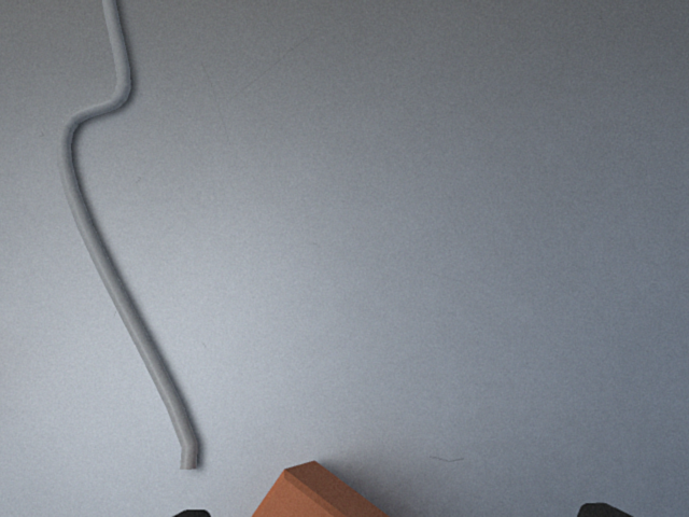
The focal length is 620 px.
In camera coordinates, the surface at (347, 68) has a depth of 9.3 in.
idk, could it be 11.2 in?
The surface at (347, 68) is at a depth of 9.3 in.
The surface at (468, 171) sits 8.6 in from the camera.
